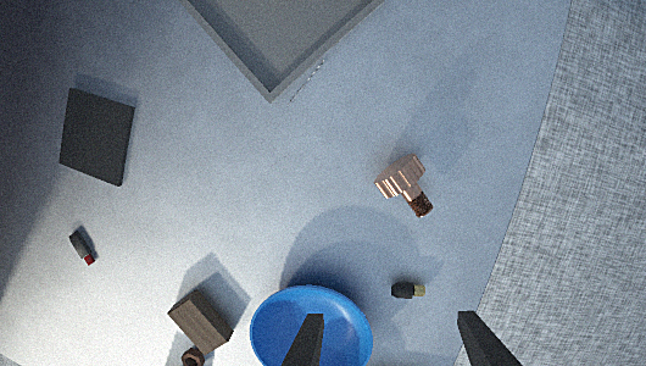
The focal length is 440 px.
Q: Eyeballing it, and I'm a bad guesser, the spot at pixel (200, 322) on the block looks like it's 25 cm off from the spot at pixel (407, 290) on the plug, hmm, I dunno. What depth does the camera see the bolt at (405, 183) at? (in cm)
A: Approx. 39.2 centimeters
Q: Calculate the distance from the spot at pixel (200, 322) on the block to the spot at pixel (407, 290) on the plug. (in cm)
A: Approx. 23.7 centimeters
